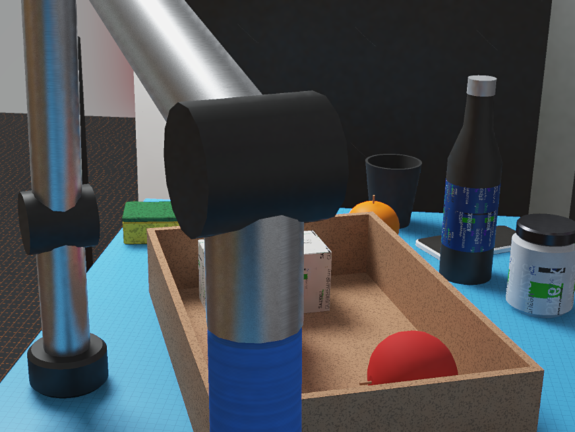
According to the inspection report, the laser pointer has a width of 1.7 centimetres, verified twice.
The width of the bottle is 5.8 centimetres.
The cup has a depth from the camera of 119.8 centimetres.
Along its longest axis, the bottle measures 23.6 centimetres.
